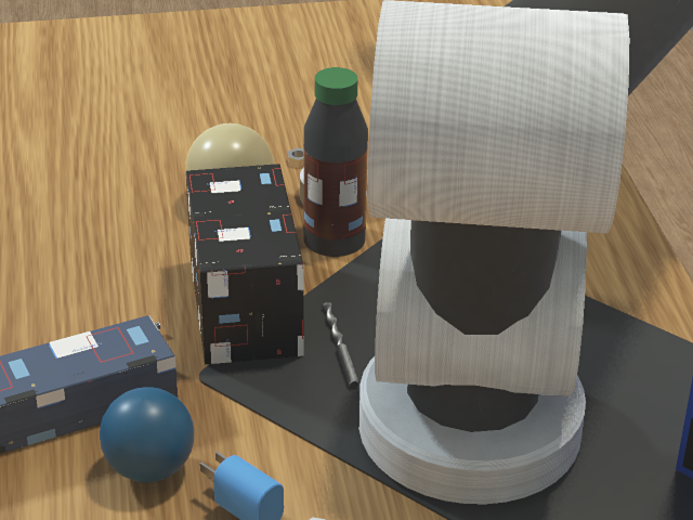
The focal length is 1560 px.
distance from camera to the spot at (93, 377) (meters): 0.965
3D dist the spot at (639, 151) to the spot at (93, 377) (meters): 2.214
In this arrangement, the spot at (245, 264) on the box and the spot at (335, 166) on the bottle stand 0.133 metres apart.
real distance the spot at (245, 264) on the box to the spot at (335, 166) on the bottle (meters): 0.133
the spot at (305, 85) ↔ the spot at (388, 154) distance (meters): 0.642
